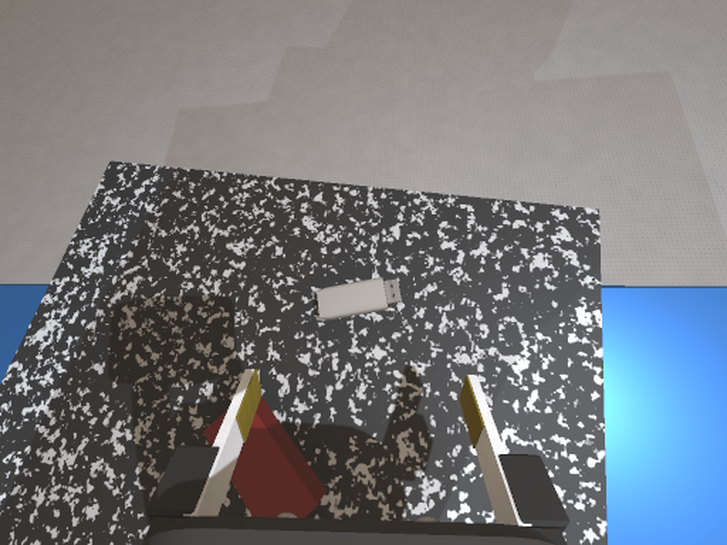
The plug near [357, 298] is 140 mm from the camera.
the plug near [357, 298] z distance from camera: 140 mm
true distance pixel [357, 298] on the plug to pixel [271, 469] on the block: 74 mm
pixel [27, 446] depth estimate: 146 mm
